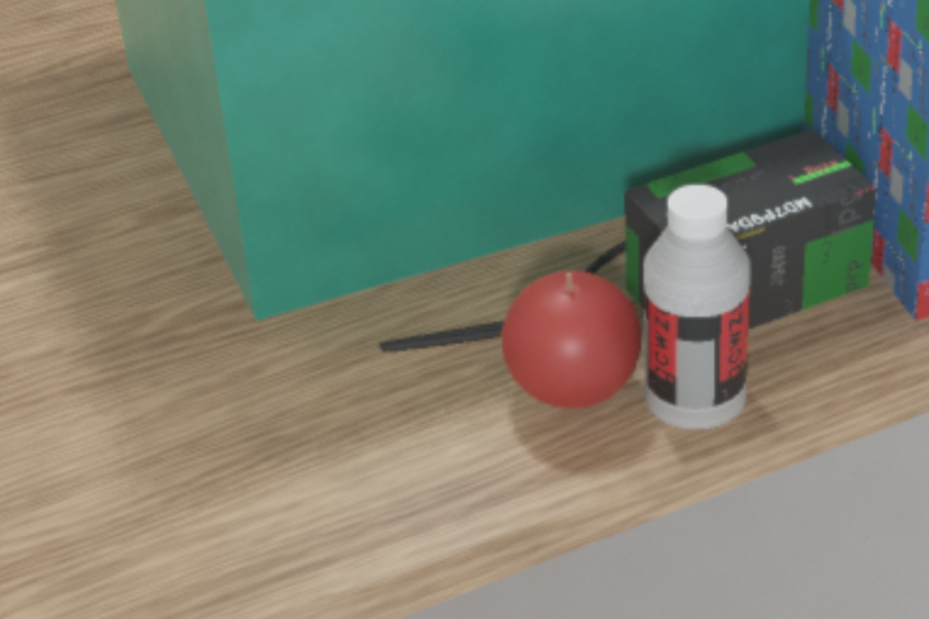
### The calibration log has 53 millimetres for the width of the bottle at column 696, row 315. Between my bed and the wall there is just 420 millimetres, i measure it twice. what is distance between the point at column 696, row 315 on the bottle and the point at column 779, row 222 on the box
103 millimetres

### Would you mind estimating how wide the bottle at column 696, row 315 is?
53 millimetres

